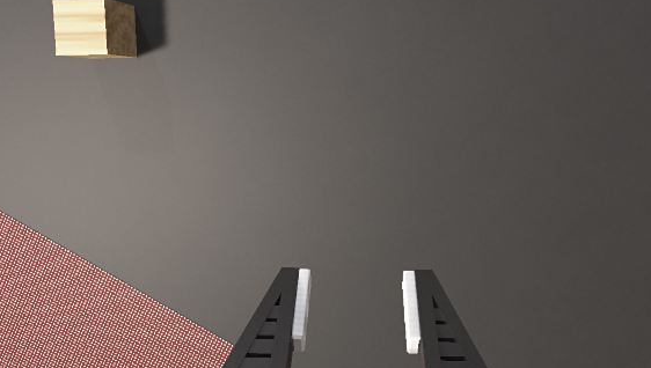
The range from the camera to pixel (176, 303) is 0.433 meters.
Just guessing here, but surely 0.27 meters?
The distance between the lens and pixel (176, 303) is 0.433 meters.
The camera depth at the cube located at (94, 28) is 0.368 meters.
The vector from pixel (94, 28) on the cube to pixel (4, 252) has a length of 1.415 meters.
